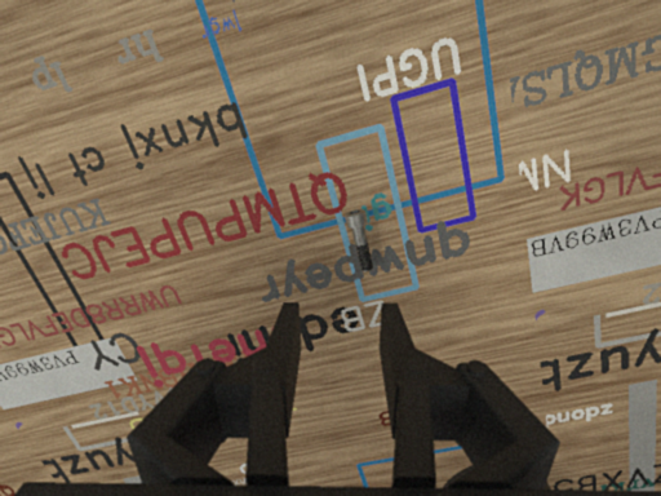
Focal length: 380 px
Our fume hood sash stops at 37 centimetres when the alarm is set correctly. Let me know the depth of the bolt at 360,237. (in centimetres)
Approximately 22.5 centimetres.
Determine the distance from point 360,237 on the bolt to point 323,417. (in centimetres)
Around 14.9 centimetres.
